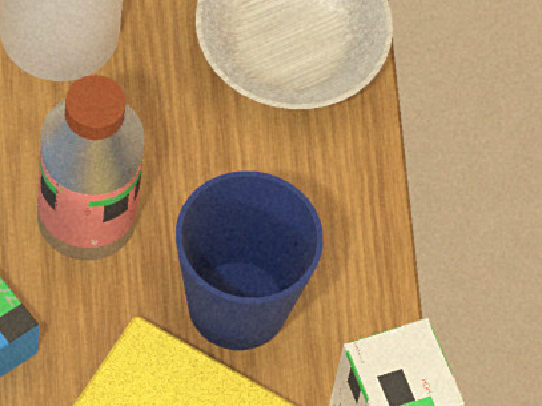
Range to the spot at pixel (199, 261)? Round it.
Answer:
approx. 6 ft
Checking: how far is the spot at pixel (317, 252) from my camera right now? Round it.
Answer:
approx. 6 ft
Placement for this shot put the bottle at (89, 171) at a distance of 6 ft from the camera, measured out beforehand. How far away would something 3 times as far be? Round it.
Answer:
18 ft
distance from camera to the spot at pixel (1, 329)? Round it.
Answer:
approx. 6 ft
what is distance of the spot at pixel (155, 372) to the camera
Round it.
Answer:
approx. 6 ft
